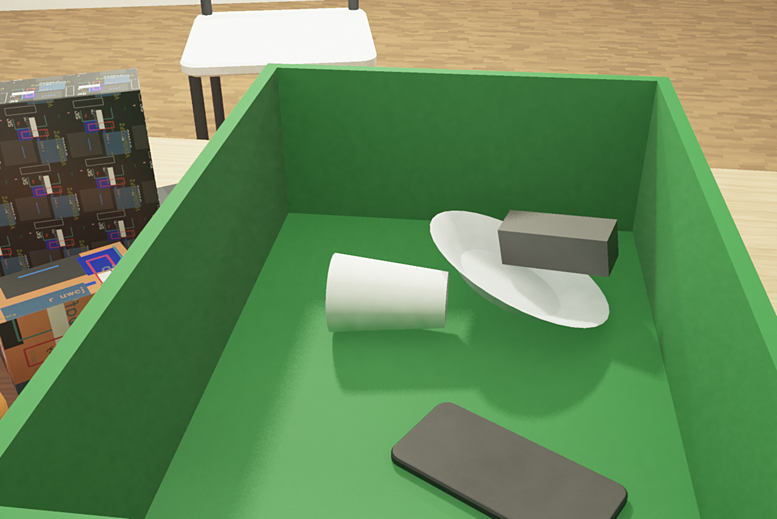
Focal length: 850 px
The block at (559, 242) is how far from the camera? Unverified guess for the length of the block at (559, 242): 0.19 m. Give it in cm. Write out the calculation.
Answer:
Real size ≈ 10.7 cm
Endpoints: (498, 238), (618, 248)
Size in the image = √((618 - 498)² + (248 - 238)²) = 120 px
Distance from the camera = focal length · real size / size in the image = 850 · 10.7 / 120 = 75.8 cm
